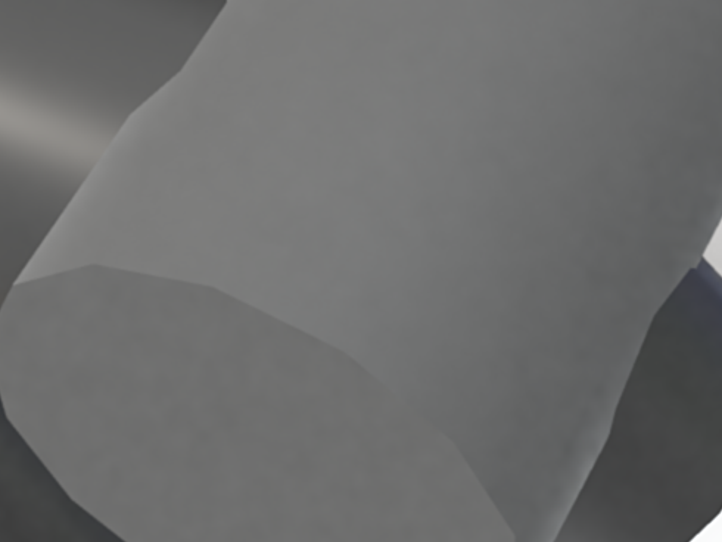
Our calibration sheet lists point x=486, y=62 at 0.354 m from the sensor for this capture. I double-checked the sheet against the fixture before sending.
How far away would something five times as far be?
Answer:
That would be 1.77 m.
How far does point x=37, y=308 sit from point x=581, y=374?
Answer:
I get 0.072 m.
